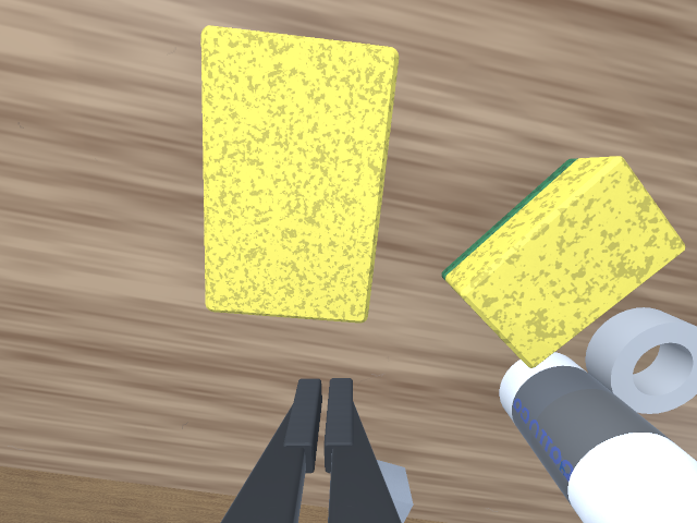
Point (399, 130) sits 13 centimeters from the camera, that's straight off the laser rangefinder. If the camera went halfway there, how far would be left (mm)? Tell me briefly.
That would be 65 millimetres.
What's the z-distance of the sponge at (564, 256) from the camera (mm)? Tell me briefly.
The depth is 118 millimetres.
